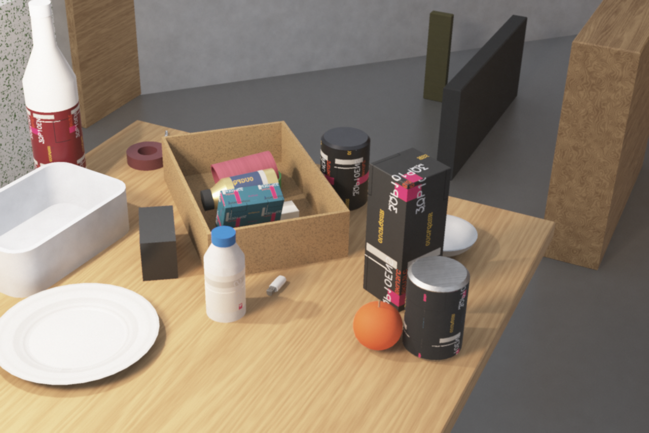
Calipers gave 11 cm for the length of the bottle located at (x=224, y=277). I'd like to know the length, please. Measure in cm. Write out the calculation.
True size = 11.0 cm (from the question)
Answer: 11.0 cm
